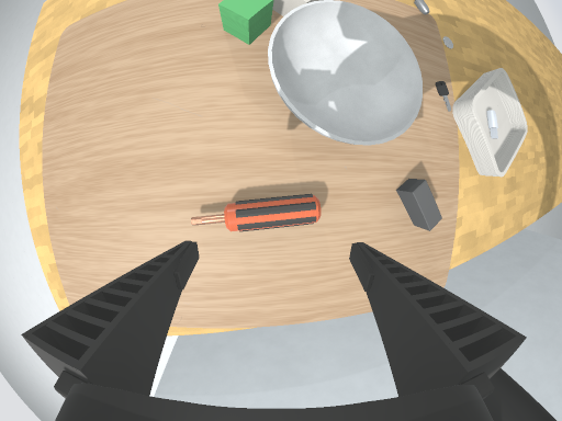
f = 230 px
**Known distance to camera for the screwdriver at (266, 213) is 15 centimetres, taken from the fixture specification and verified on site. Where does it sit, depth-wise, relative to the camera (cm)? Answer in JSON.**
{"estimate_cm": 15}

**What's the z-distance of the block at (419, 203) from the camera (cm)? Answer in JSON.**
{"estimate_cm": 15.8}

